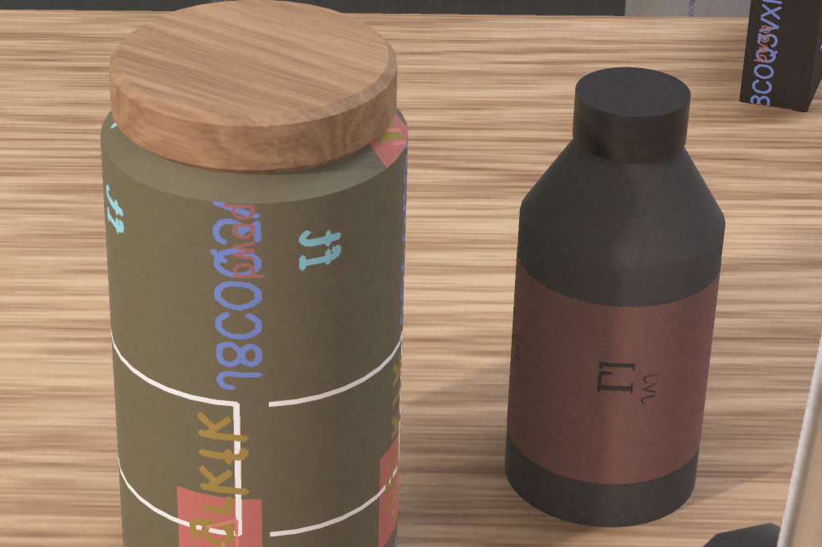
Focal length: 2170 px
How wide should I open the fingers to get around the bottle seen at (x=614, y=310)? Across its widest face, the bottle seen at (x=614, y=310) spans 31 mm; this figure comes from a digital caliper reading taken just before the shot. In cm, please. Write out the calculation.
Actual span = 3.1 cm (your figure)
No estimate is needed, so the answer is 3.1 cm.
